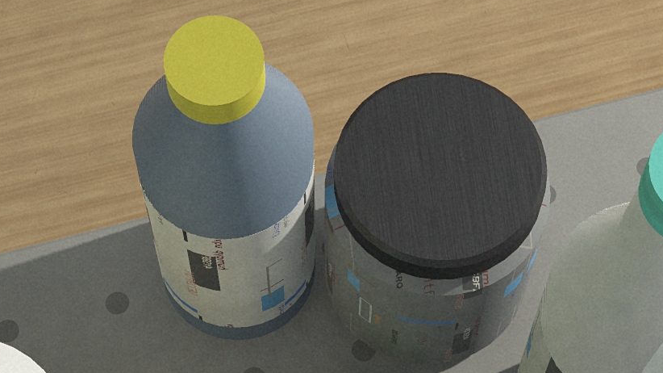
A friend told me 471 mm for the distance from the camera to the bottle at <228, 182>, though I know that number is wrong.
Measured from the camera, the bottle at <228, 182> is 570 mm away.
